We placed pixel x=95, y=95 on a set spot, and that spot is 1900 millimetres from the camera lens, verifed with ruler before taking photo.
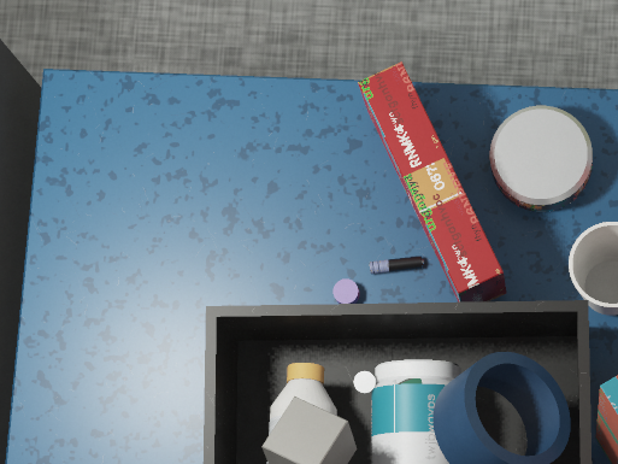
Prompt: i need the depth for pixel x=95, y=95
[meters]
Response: 1.9 metres

